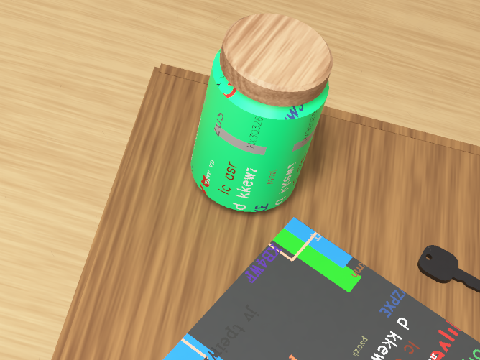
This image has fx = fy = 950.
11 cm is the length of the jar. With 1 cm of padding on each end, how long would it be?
13 cm.
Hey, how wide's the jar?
6 cm.
